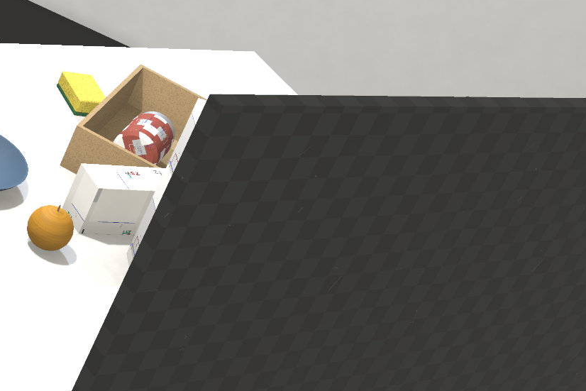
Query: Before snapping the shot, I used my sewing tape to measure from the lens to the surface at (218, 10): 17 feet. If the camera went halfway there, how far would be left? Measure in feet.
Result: 8.5 feet
